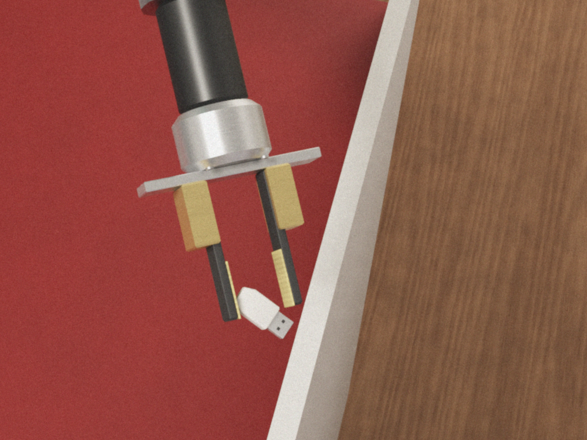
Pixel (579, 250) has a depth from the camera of 236.2 centimetres.
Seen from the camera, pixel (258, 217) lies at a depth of 124.2 centimetres.
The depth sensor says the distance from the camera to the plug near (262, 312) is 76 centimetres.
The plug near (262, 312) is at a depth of 76 centimetres.
